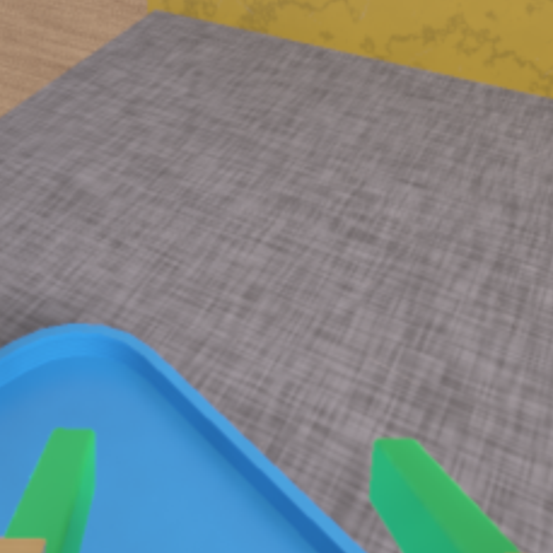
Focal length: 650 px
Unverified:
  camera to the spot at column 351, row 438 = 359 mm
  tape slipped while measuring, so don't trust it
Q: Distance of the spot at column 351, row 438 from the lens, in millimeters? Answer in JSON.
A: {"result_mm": 286}
